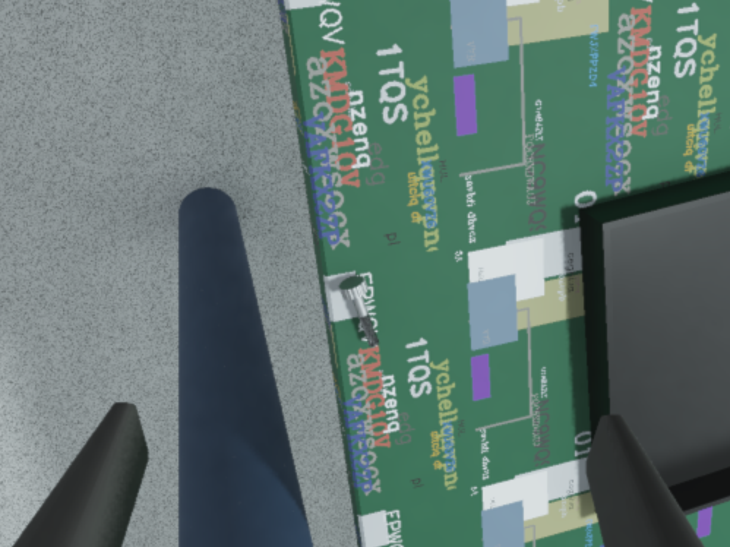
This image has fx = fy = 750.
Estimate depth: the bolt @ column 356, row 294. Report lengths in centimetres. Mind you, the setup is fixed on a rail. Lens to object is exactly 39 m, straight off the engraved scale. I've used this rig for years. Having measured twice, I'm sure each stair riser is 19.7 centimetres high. That 39 m doesn't fit this picture. I'd estimate 38.6 centimetres.
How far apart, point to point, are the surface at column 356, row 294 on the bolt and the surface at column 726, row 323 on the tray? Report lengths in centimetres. 24.6 centimetres.
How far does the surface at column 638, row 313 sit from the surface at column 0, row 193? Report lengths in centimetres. 95.9 centimetres.
